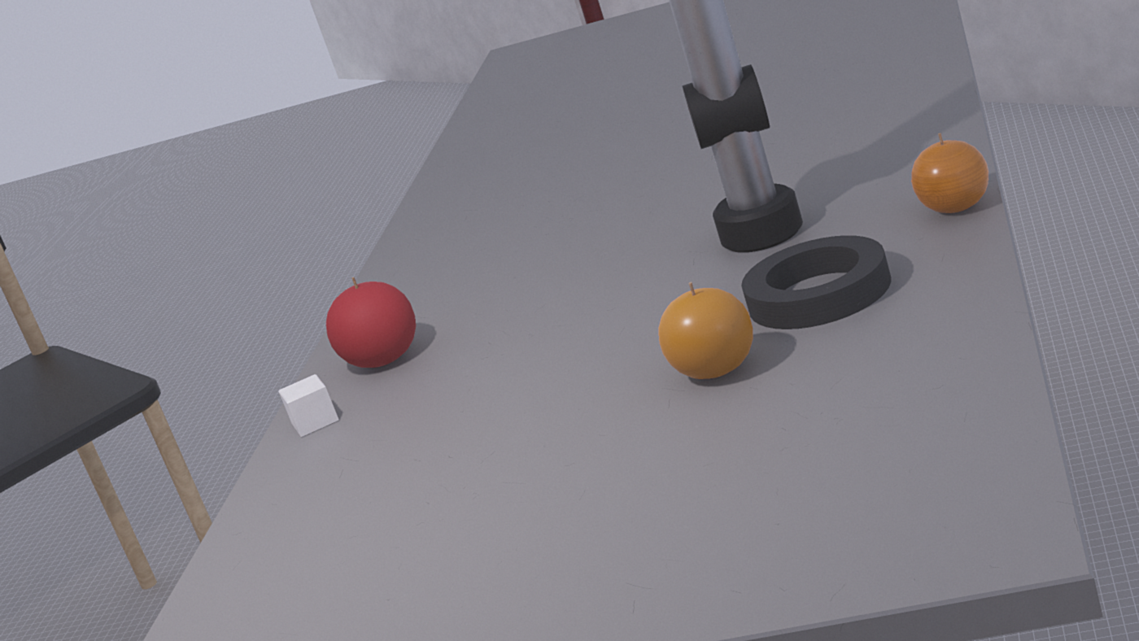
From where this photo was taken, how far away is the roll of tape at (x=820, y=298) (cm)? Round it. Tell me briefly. Roughly 137 cm from the viewpoint.
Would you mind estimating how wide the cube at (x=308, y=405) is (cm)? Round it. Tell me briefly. Close to 4 cm.
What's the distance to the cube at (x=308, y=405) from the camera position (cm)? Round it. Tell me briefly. I'd estimate 148 cm.
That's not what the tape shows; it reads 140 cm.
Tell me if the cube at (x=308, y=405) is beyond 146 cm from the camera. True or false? false
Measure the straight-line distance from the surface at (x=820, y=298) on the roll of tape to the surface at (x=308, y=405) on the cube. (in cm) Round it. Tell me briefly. 41 cm
